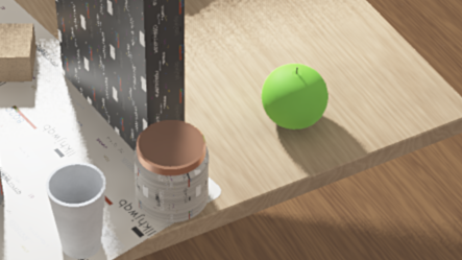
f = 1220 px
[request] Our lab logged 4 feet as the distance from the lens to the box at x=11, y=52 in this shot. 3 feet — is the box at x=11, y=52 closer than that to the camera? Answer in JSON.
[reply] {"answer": false}
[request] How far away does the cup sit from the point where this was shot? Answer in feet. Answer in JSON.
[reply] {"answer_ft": 3.4}
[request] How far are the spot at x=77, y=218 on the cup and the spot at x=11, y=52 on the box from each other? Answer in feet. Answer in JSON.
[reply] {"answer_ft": 0.8}
